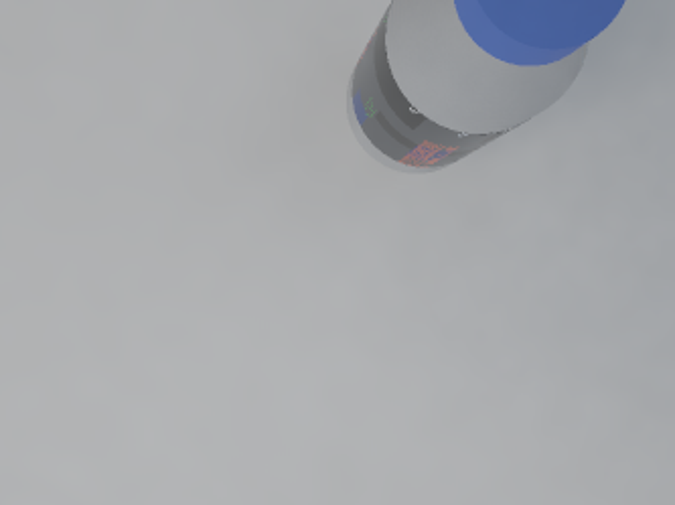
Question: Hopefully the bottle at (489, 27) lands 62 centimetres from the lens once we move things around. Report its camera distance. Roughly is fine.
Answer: ~18 centimetres.

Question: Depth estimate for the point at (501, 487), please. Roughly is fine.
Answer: ~30 centimetres.

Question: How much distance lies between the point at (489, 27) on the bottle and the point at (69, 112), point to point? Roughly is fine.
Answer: ~15 centimetres.

